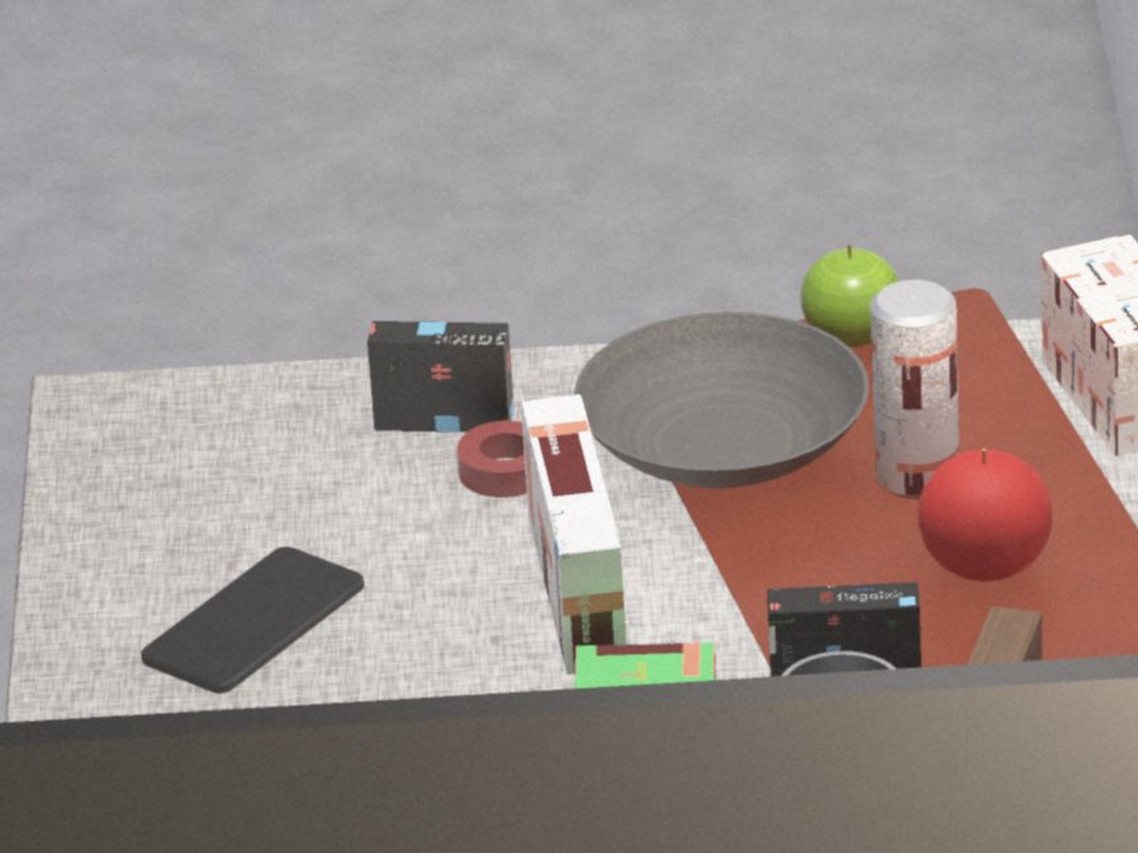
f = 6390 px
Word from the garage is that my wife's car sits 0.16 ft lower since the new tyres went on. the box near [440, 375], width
Approx. 0.3 ft
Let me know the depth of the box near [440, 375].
Approx. 13.4 ft
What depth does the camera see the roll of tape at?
Approx. 13.2 ft
